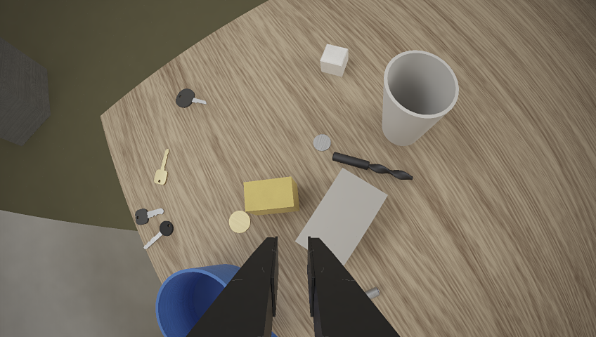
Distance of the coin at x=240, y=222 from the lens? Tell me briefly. Measured from the camera, the coin at x=240, y=222 is 338 millimetres away.
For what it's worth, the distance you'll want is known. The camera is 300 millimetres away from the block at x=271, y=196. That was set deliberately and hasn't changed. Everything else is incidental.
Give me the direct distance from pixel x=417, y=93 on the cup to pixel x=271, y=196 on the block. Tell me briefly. Pixel x=417, y=93 on the cup and pixel x=271, y=196 on the block are 186 millimetres apart.
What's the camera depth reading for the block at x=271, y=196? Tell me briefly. The camera sees the block at x=271, y=196 at a depth of 300 millimetres.
